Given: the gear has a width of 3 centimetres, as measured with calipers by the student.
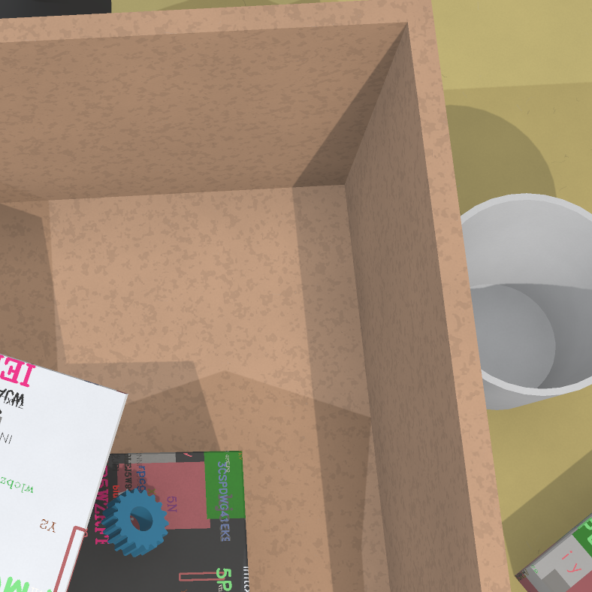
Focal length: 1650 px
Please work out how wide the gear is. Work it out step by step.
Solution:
Real span = 3.0 cm (from the question)
Answer: 3.0 cm
